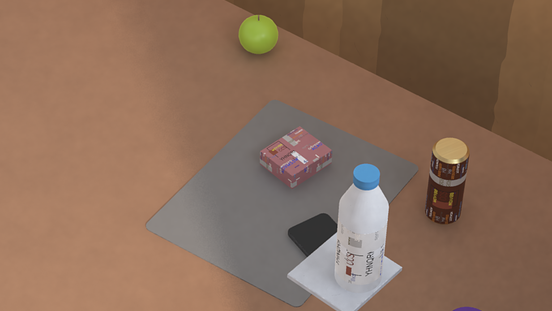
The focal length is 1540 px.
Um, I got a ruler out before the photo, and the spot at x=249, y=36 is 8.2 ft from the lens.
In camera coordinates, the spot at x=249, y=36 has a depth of 8.2 ft.
